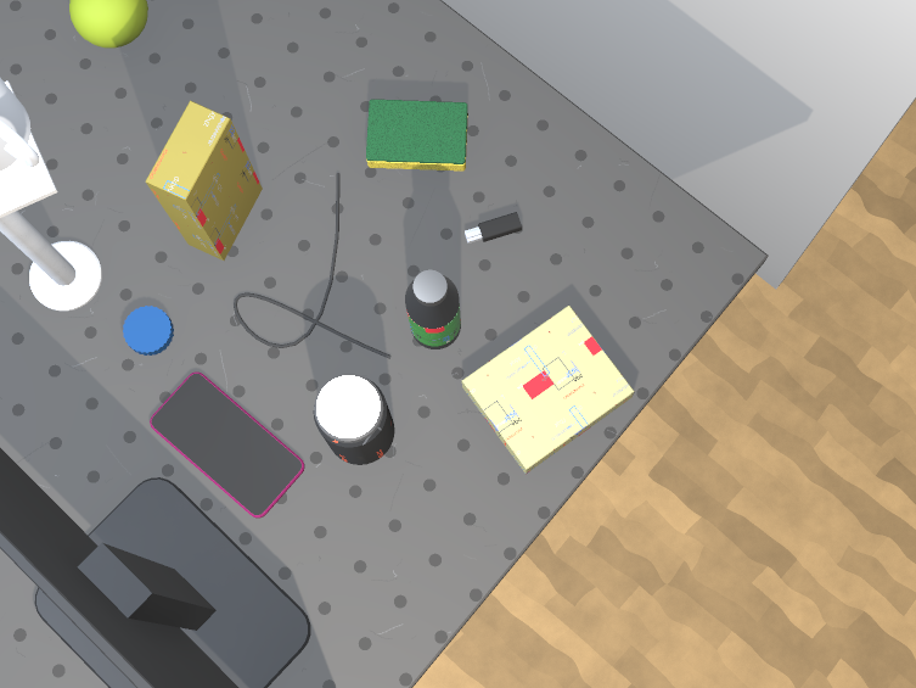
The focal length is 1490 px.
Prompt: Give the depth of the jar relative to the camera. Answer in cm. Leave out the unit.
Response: 129

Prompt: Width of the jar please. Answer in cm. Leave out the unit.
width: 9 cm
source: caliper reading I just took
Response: 9

